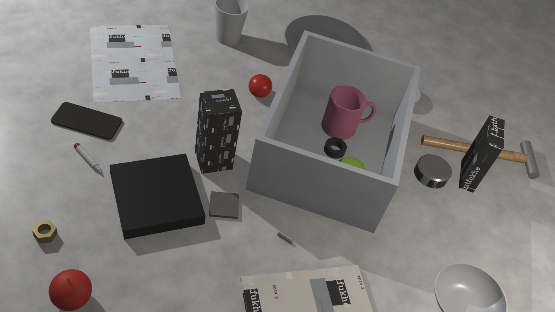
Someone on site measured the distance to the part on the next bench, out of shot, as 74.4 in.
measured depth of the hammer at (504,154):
58.4 in
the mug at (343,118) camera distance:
54.8 in
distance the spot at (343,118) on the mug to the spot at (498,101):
21.4 in
